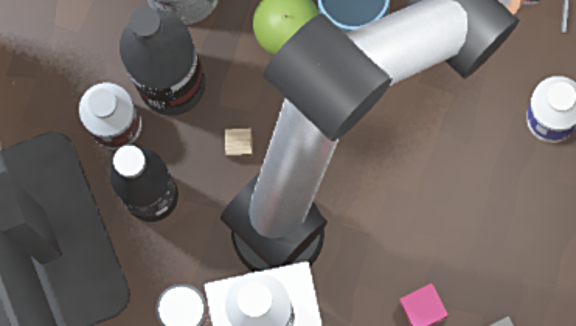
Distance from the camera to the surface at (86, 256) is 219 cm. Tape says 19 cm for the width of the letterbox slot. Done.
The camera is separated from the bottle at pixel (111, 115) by 212 cm.
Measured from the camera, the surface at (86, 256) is 219 cm away.
